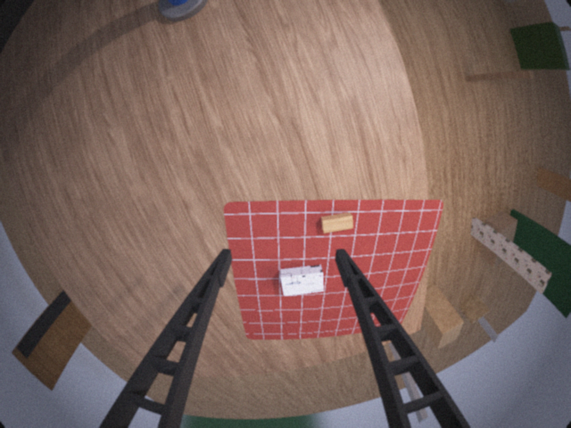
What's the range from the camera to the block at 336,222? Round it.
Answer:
I'd say 37cm.
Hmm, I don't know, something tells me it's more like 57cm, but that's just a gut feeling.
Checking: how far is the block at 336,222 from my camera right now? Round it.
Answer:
It's roughly 37cm from the lens.
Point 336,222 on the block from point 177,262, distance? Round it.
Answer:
Somewhere around 33cm.
